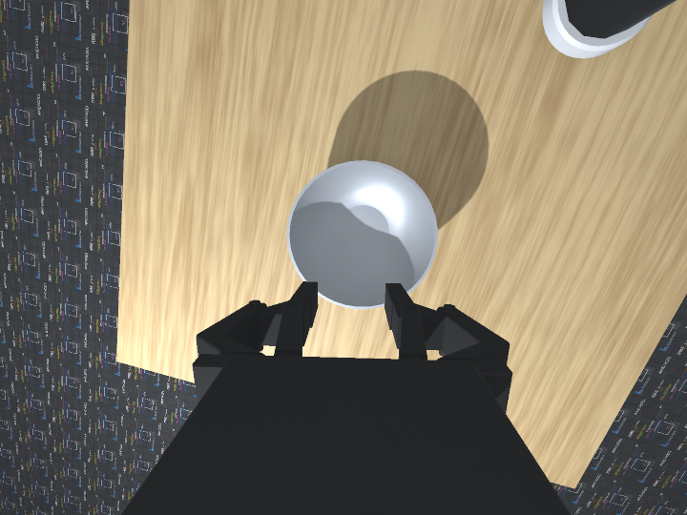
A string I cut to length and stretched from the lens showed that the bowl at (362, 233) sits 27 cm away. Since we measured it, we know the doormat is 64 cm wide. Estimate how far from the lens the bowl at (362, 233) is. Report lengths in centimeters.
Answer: 27 centimetres.
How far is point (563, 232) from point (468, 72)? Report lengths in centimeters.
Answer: Approx. 15.2 centimetres.
